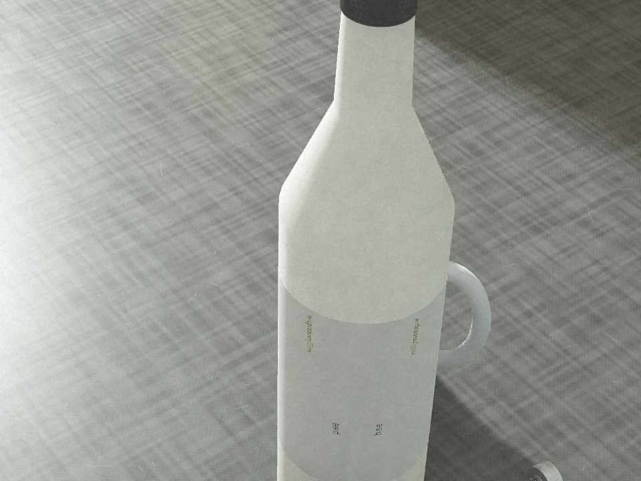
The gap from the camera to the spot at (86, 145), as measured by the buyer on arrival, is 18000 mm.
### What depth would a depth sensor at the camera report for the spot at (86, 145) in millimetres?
That 18000 mm doesn't fit this picture. I'd estimate 929 mm.

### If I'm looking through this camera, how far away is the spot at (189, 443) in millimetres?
737 mm

